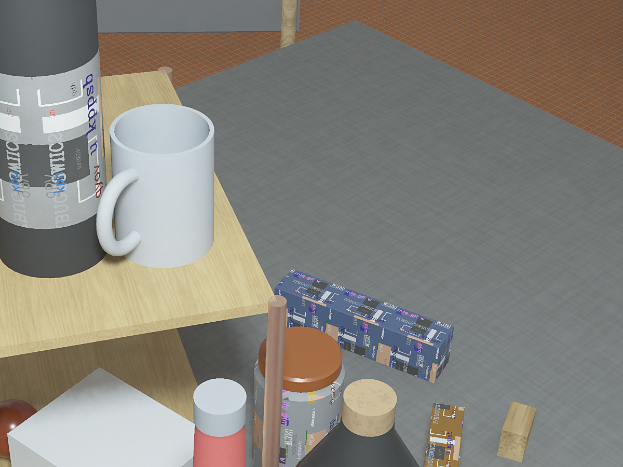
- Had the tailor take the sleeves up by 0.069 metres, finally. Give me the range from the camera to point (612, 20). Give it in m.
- The depth of point (612, 20) is 3.93 metres.
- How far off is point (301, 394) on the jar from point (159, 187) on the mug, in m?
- The 3D distance between point (159, 187) on the mug and point (301, 394) on the jar comes to 0.26 metres.
